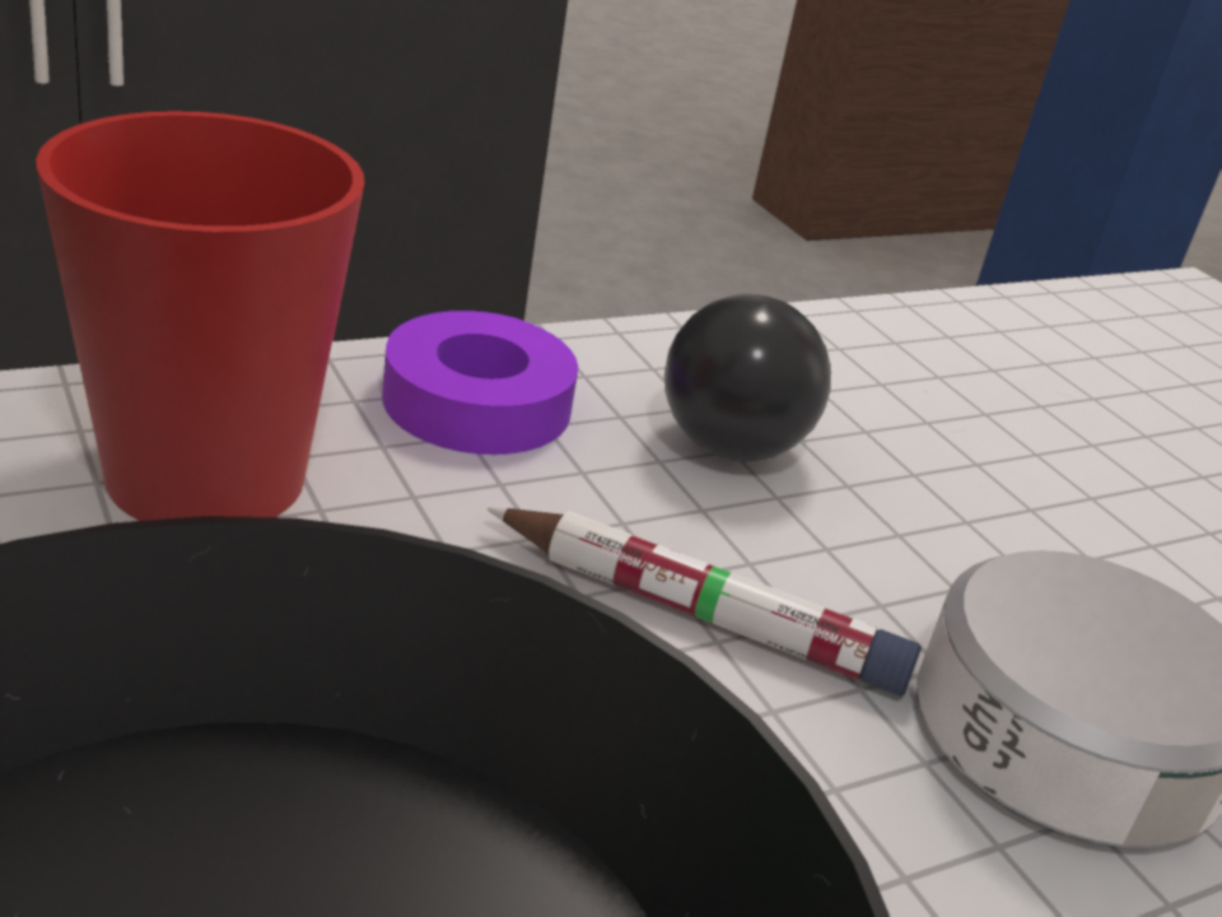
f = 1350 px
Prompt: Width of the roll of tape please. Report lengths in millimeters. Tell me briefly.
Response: About 63mm across.

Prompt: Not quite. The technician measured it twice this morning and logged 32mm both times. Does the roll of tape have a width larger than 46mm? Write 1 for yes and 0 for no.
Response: 0

